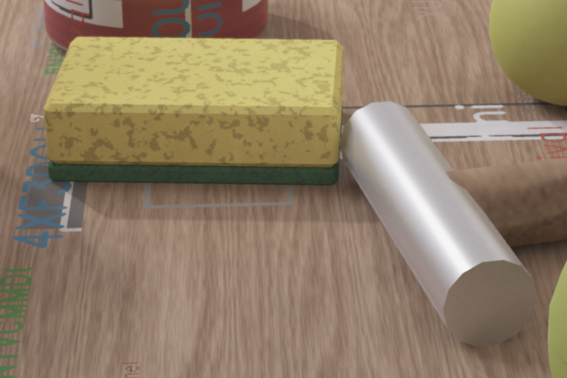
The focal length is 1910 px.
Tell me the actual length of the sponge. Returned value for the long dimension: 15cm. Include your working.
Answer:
Physical size = 15.0 cm (given)
Answer: 15.0 cm
